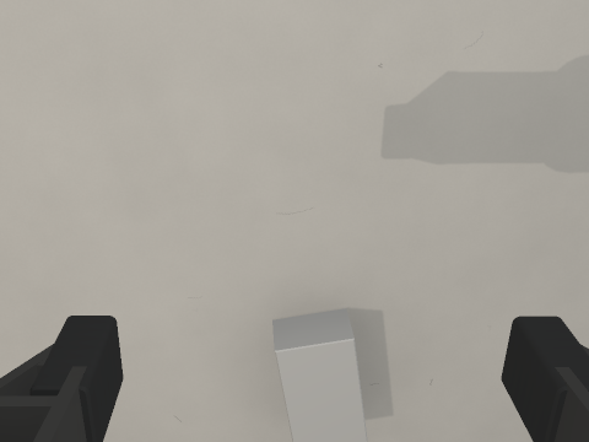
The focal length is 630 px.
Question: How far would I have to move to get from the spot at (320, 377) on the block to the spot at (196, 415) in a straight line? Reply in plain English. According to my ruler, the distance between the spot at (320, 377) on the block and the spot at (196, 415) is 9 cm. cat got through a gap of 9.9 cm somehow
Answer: It's 9 cm, as stated.

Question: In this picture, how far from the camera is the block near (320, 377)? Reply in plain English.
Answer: 33 cm.

